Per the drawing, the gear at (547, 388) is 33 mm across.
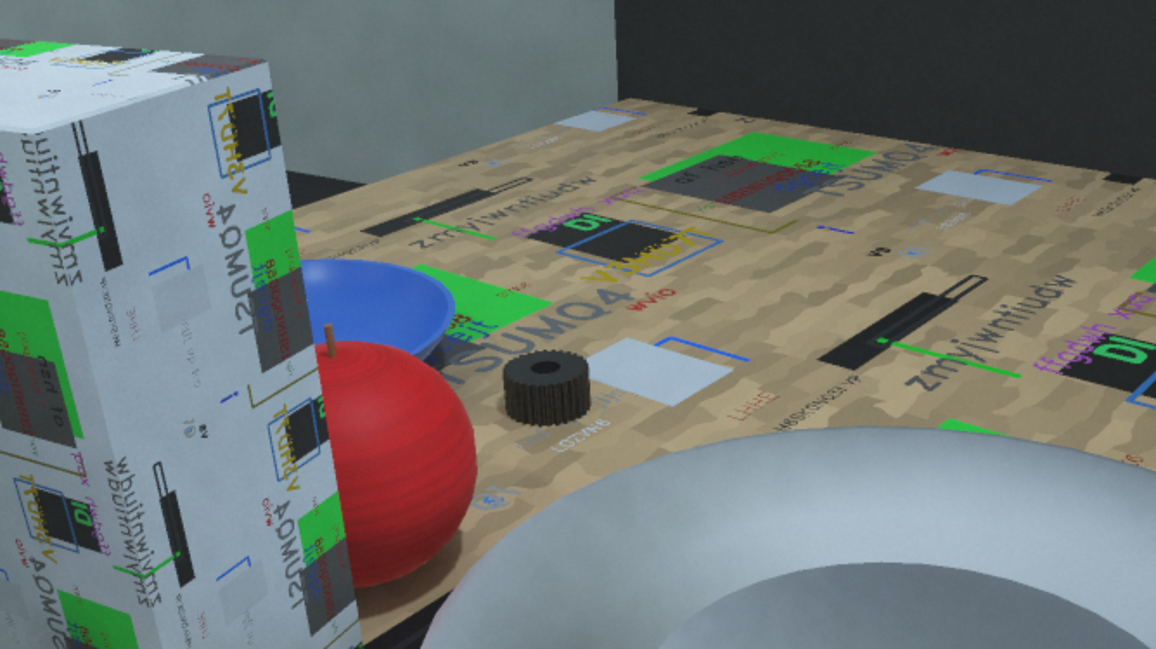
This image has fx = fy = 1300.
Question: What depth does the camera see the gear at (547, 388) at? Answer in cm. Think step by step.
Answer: True size ≈ 3.3 cm (given)
Opposite edges: (504, 392), (588, 384)
Size in the image = √((588 - 504)² + (392 - 384)²) = 84 px
Depth = focal length × true size / size in the image = 1300 × 3.3 / 84 = 51.1 cm
